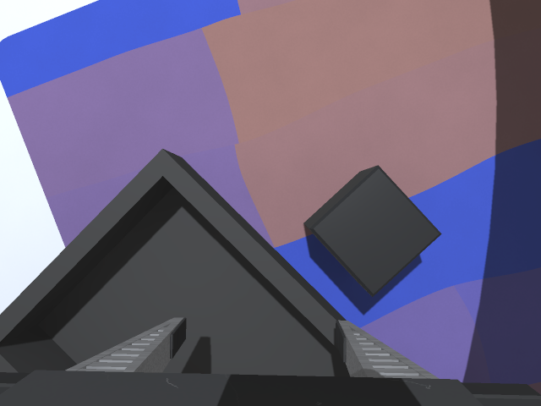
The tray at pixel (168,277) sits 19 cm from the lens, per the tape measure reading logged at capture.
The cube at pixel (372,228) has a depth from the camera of 15.5 cm.
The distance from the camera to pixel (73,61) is 19.3 cm.
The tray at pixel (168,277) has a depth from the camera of 19 cm.
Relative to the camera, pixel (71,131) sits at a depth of 19.3 cm.
